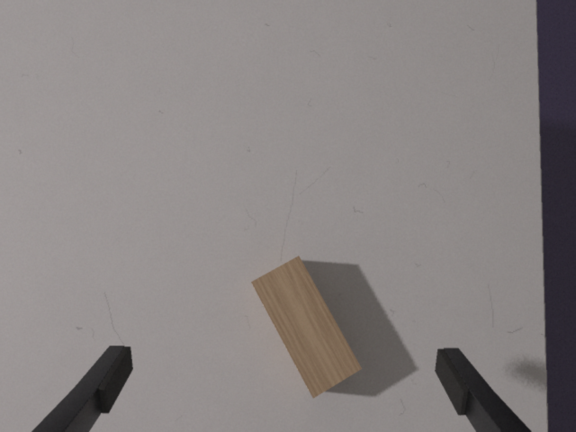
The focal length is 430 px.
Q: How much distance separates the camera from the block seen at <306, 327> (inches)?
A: 9.8
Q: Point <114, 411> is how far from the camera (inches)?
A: 10.1
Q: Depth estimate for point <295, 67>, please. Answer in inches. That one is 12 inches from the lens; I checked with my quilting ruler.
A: 12
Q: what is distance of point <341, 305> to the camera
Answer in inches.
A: 10.8
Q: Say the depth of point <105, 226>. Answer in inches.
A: 10.8
